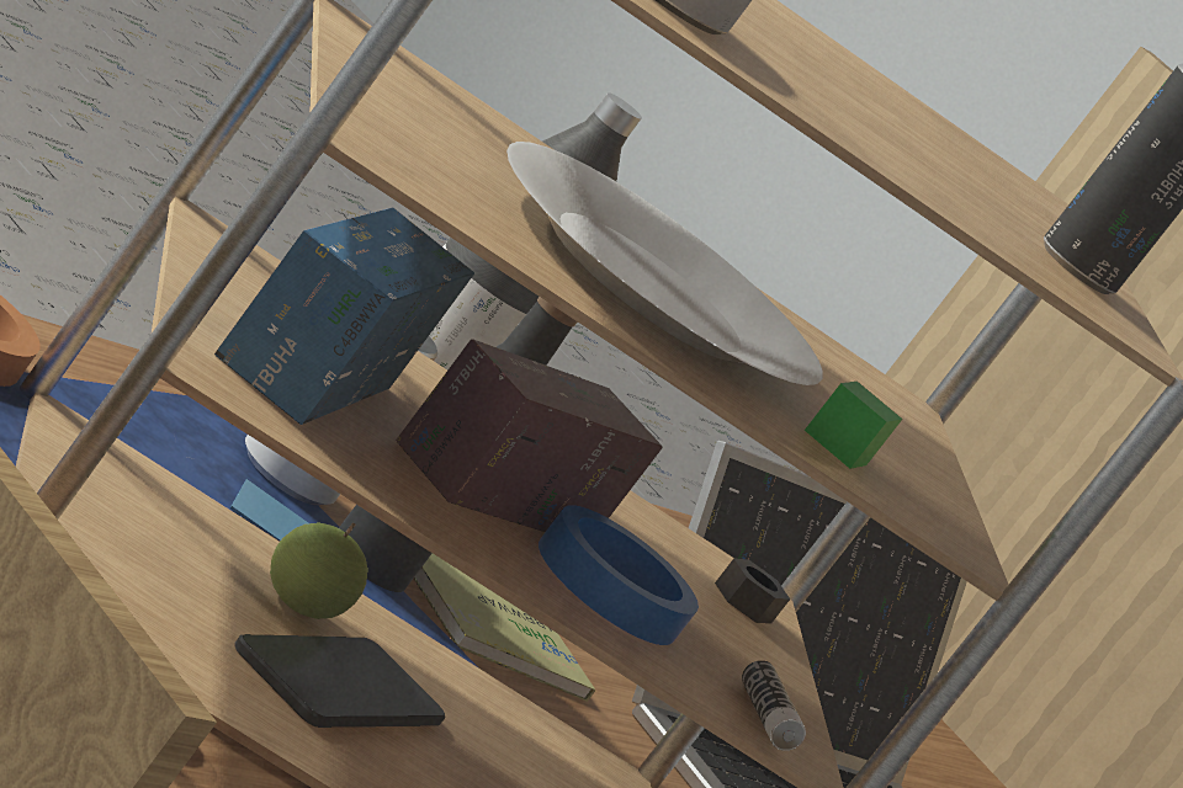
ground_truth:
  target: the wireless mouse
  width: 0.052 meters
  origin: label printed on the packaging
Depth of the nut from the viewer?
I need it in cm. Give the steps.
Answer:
Actual size ≈ 4.2 cm
Edge pixels: (725, 570), (779, 611)
Size in the image = √((779 - 725)² + (611 - 570)²) = 68 px
Focal length ≈ 3970 px
Depth = focal length · actual size / size in the image = 3970 · 4.2 / 68 = 245.2 cm
